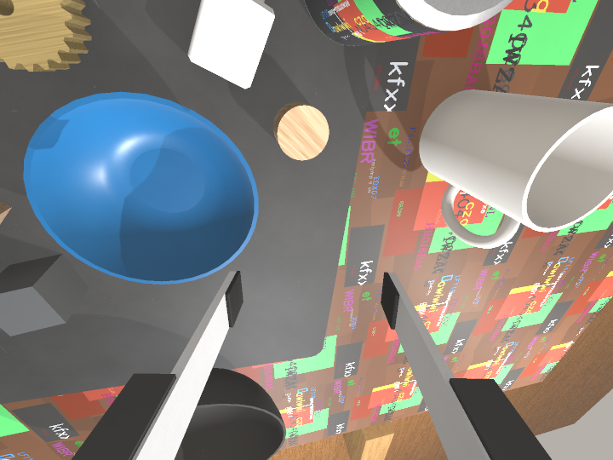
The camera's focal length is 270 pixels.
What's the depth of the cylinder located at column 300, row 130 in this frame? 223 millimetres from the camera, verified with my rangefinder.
223 millimetres
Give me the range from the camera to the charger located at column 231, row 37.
188 millimetres
